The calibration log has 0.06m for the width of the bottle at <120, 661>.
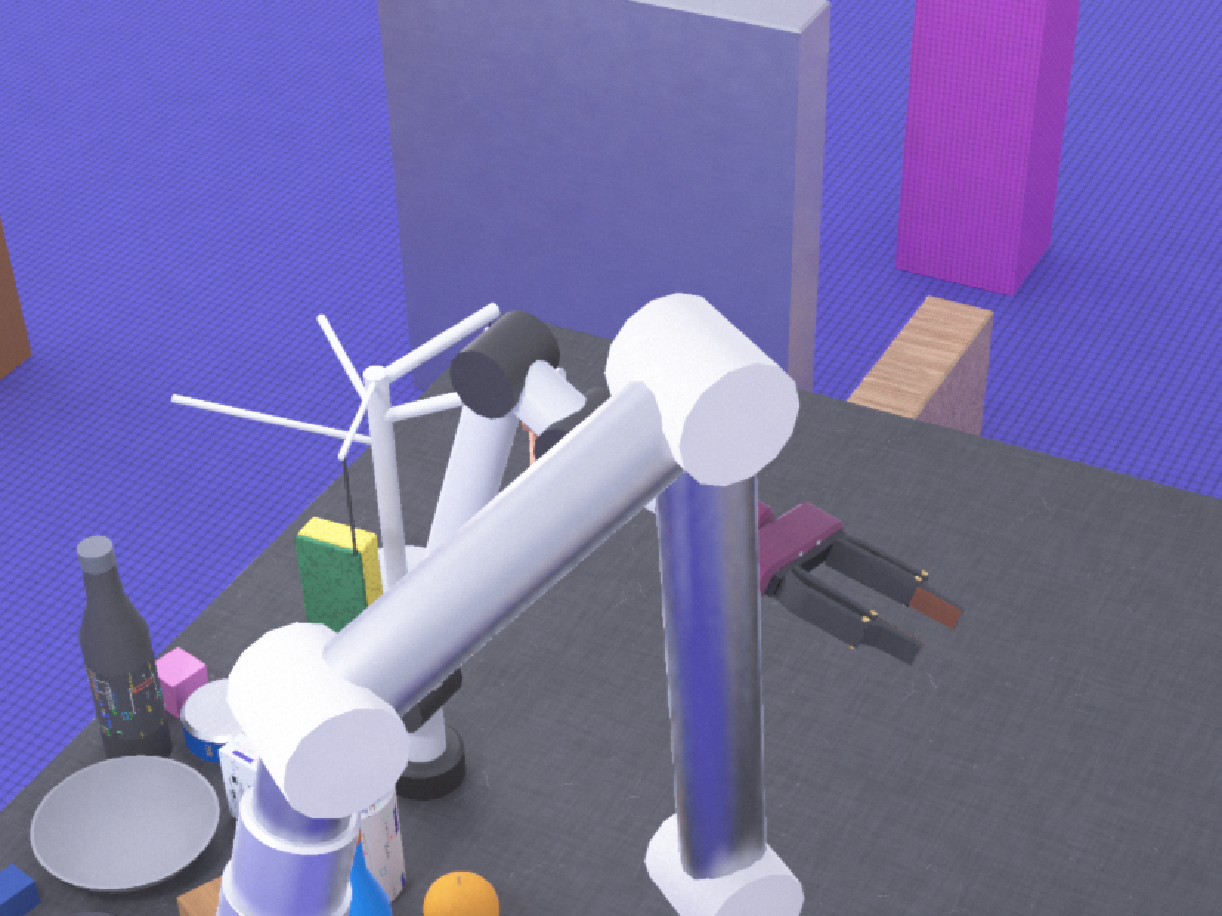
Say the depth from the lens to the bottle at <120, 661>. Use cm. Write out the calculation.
Actual size ≈ 6.0 cm (given)
Opposite edges: (82, 657), (150, 643)
Apparent size = sqrt((150 - 82)^2 + (657 - 643)^2) = 69 px
Focal length ≈ 2260 px
Depth = focal length * actual size / apparent size = 2260 * 6.0 / 69 = 196.5 cm
